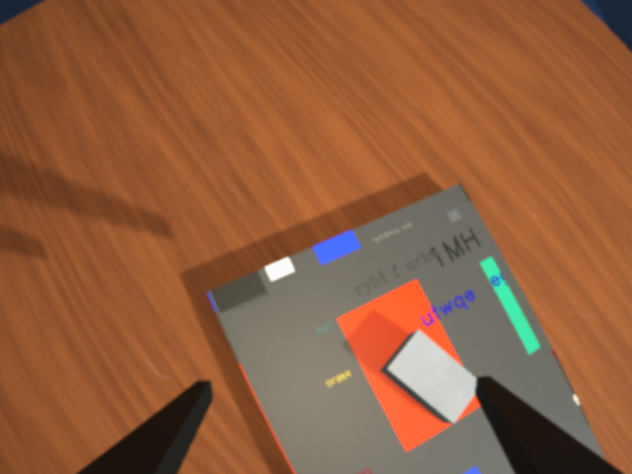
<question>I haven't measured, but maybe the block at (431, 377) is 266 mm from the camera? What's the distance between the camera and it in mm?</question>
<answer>222 mm.</answer>
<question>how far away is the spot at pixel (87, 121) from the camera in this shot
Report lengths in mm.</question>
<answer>282 mm.</answer>
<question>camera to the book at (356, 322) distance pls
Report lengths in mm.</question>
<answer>244 mm.</answer>
